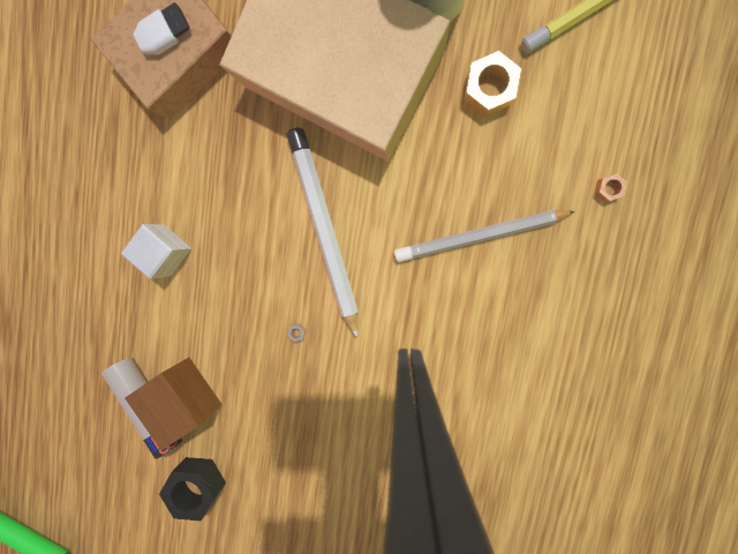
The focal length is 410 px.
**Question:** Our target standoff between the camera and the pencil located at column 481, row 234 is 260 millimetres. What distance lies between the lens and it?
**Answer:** I'd estimate 231 millimetres.

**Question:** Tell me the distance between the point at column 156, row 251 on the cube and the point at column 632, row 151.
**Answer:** My estimate is 274 millimetres.

